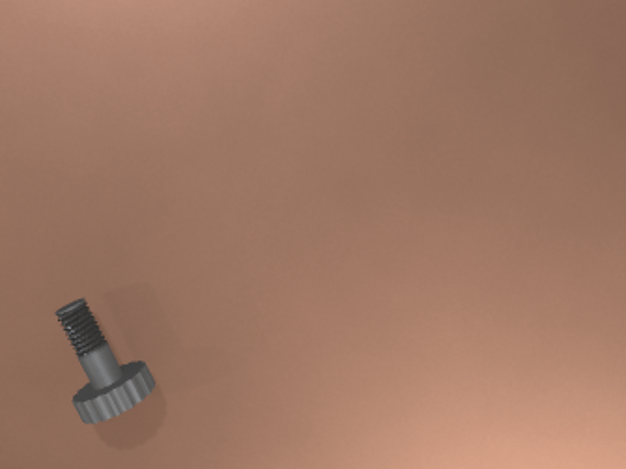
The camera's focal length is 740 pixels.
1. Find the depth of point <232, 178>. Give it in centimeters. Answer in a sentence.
The depth at point <232, 178> is 18 centimetres.
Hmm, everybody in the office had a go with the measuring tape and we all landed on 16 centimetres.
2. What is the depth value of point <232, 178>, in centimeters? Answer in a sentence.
Along the camera's viewing axis, point <232, 178> is 16 centimetres out.
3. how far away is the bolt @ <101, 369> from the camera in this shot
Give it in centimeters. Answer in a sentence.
The bolt @ <101, 369> is at a depth of 15 centimetres.
